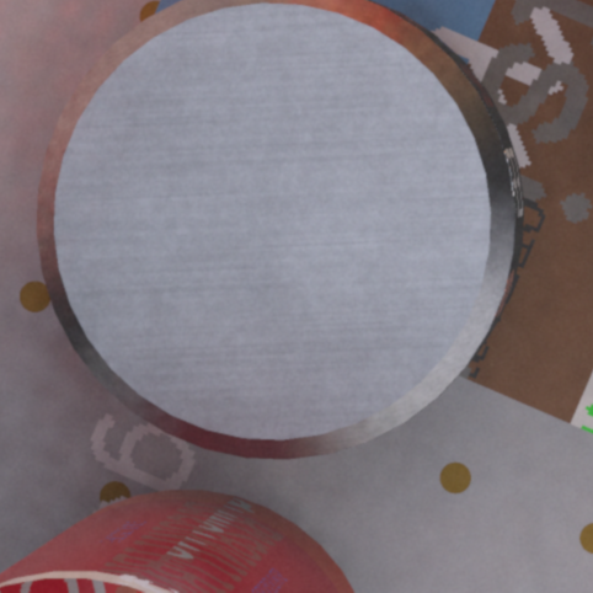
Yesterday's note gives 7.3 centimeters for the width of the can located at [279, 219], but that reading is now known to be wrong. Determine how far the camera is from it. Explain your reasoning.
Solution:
Real size ≈ 8.4 cm
Edge pixels: (101, 56), (454, 380)
Apparent size = sqrt((454 - 101)^2 + (380 - 56)^2) = 479 px
Focal length ≈ 2850 px
Distance from the camera = focal length * real size / apparent size = 2850 * 8.4 / 479 = 50.0 cm
